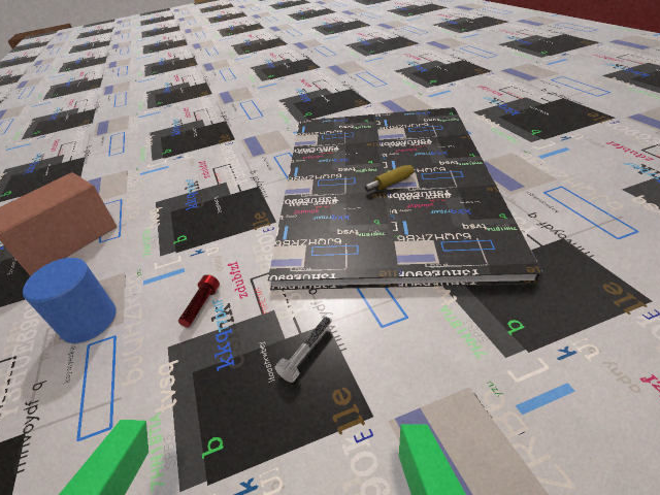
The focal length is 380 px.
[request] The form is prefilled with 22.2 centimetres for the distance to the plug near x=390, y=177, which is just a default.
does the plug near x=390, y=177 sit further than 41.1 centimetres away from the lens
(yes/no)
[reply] no
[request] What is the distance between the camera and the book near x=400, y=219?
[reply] about 26.9 centimetres
